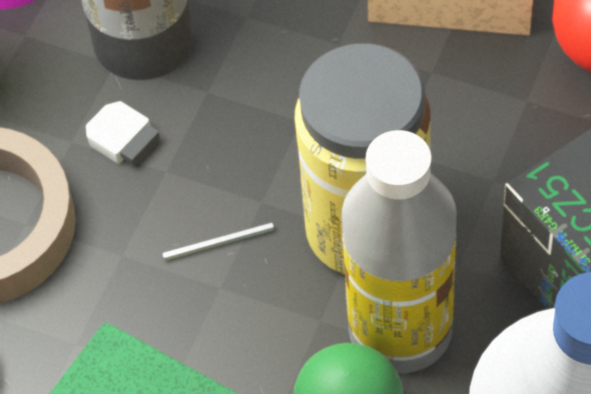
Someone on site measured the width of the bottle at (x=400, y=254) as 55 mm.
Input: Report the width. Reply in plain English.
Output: The span of the bottle at (x=400, y=254) from edge to edge is 55 mm.
